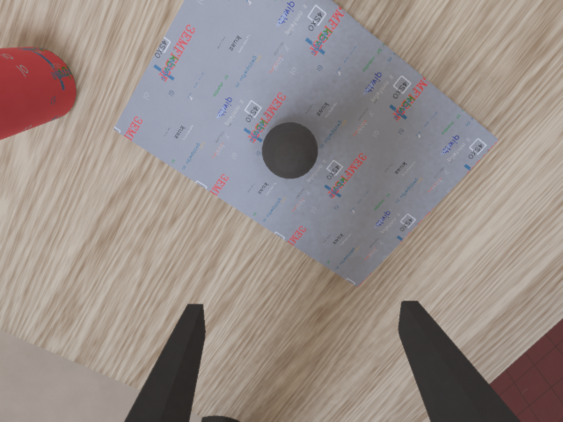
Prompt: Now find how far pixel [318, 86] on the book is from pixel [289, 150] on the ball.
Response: Approx. 2.2 in.

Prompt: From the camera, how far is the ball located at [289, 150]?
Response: Approx. 10.6 in.

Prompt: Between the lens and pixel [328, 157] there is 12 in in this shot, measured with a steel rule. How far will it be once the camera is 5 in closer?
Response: 7 in.

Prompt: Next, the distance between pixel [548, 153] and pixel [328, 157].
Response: Approx. 6.8 in.

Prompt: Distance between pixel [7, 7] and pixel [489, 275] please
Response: Approx. 17.1 in.

